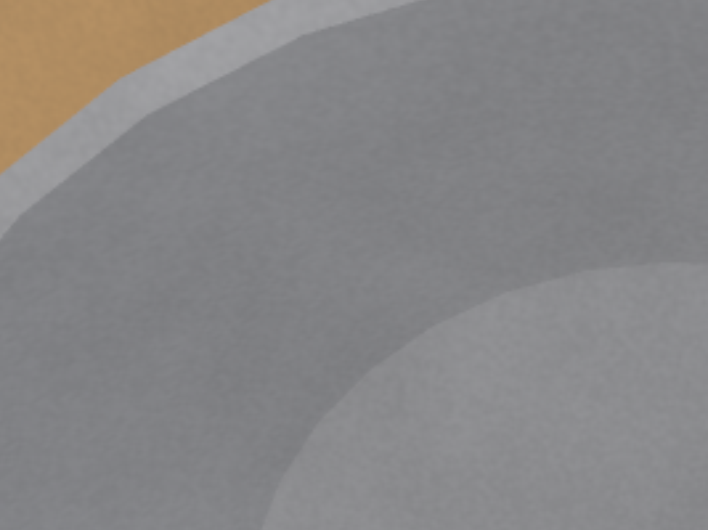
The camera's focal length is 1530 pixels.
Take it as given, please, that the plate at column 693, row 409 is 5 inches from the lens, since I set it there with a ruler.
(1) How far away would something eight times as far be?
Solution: 40 inches.
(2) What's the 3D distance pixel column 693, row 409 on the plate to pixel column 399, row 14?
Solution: 2 inches.
